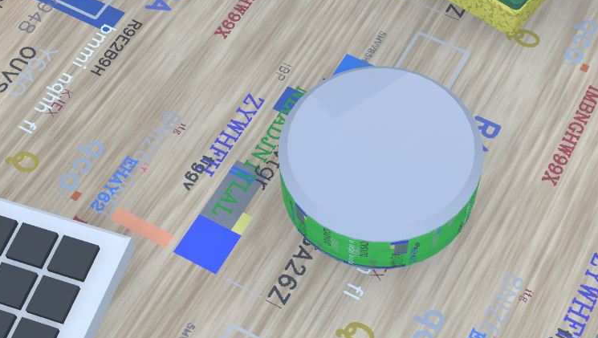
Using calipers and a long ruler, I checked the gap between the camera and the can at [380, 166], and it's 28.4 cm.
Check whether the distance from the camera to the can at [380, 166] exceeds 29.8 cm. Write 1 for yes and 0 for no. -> 0
